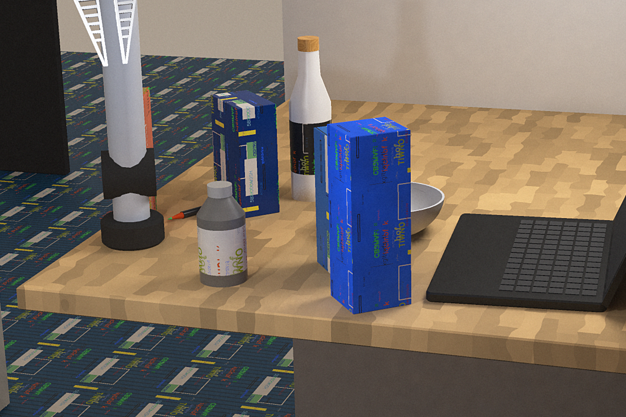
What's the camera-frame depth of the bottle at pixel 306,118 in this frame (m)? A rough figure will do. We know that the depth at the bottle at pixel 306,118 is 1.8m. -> 1.8m.
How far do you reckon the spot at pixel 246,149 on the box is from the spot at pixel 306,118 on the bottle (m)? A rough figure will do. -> ~0.1m.
